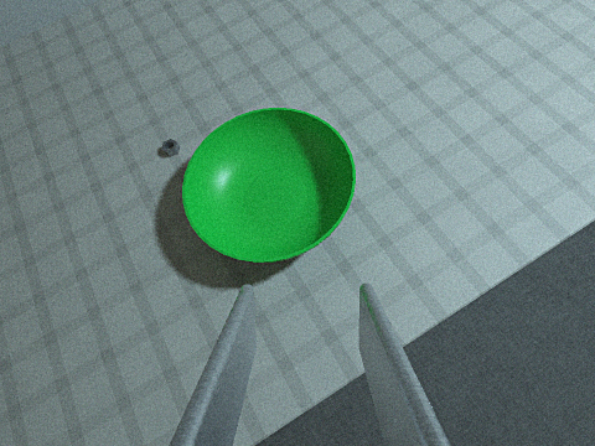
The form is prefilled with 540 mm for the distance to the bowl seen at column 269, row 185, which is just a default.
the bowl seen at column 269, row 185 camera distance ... 446 mm
